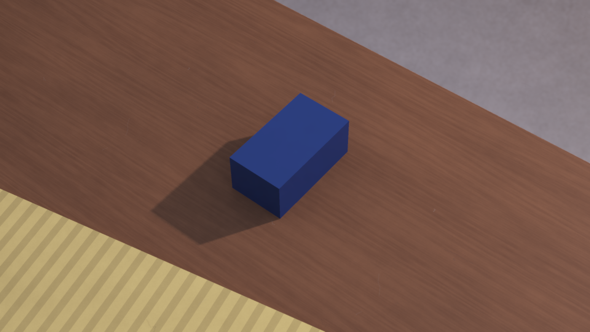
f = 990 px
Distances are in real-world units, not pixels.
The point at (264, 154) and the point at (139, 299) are 10 cm apart.
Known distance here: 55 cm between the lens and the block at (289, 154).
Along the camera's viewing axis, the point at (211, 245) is 54 cm out.
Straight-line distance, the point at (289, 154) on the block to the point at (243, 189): 4 cm.
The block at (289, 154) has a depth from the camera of 55 cm.
